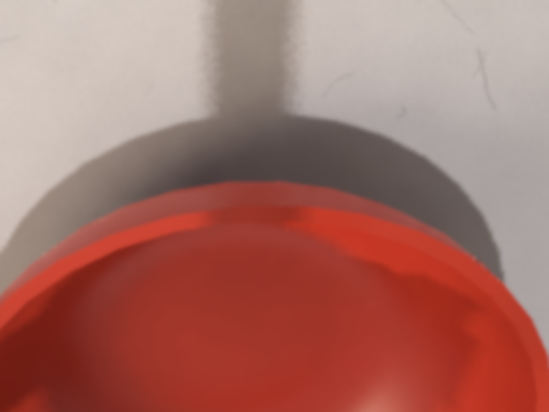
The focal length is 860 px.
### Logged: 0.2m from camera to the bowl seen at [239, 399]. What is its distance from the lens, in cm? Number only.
20

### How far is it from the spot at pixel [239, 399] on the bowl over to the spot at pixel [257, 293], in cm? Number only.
3.2

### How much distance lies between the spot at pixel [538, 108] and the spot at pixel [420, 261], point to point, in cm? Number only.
3.6

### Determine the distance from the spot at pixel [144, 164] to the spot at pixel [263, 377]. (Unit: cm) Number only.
6.1

